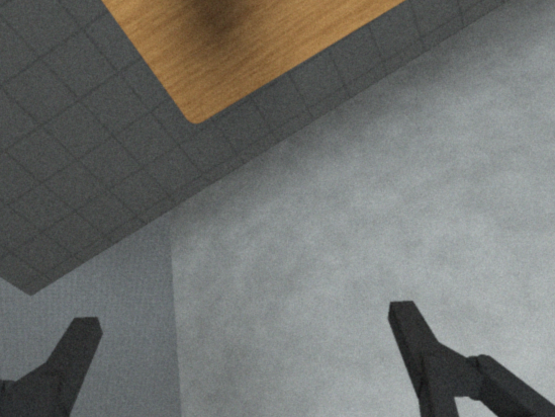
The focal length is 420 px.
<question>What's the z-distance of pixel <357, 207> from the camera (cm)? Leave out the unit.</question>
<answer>71.1</answer>
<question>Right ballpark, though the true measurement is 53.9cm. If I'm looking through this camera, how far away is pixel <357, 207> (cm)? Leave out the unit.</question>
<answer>53.9</answer>
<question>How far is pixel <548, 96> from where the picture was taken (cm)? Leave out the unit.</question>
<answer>51</answer>
